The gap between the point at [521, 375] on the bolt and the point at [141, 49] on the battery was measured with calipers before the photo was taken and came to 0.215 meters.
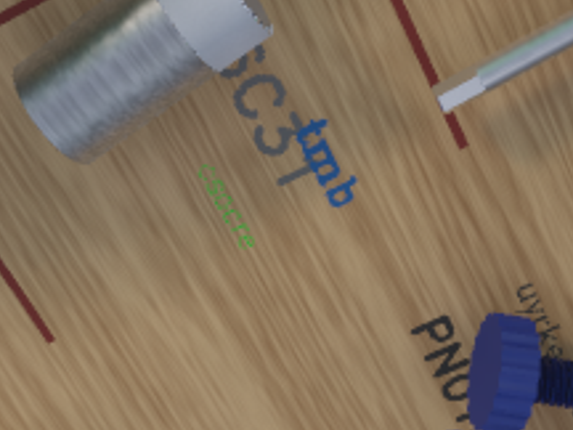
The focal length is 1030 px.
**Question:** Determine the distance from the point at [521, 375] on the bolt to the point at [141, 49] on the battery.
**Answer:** 0.215 meters

